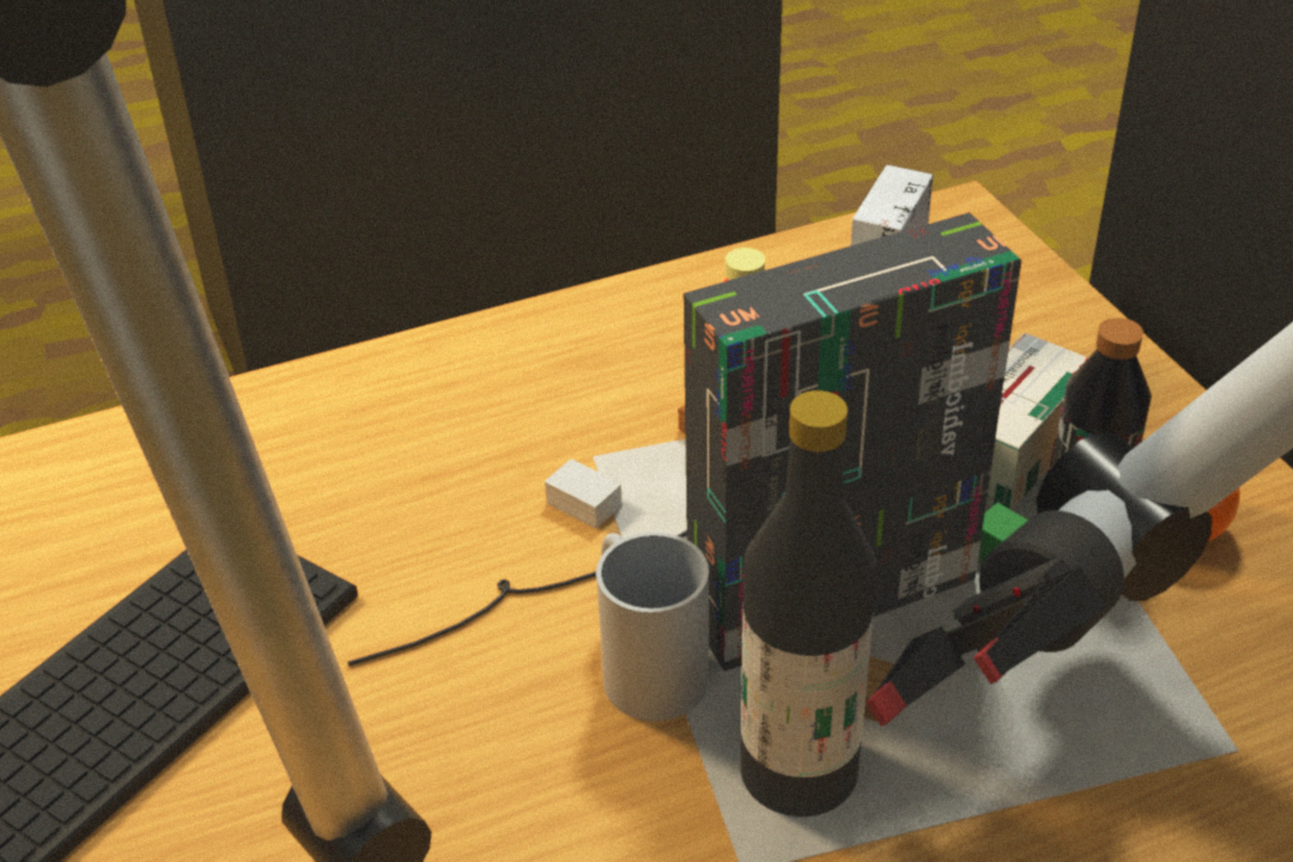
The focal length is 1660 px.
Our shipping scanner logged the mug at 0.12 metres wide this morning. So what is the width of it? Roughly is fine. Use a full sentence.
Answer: The physical width of the mug comes out to 0.12 metres.
